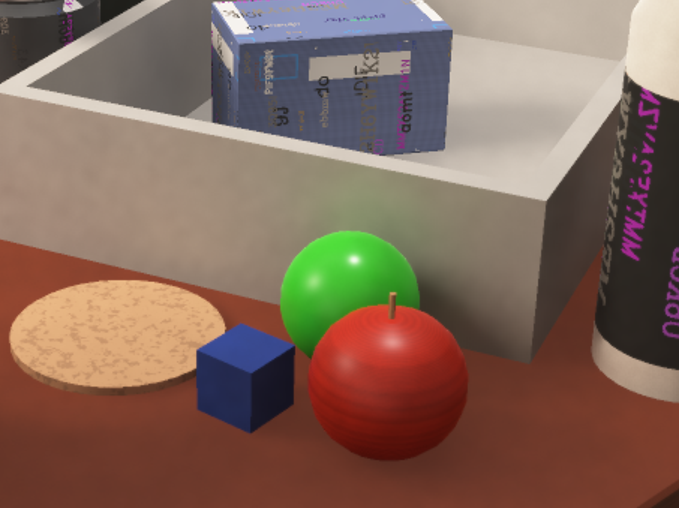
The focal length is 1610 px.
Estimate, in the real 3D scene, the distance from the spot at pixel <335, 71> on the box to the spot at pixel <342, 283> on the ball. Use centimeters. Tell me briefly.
Around 21.9 centimeters, point to point.

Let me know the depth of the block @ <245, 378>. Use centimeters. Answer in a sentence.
It's roughly 60.9 centimeters from the lens.

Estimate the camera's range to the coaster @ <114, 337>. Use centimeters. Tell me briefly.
67.2 centimeters.

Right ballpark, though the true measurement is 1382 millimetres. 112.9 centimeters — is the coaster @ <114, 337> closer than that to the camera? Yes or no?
No

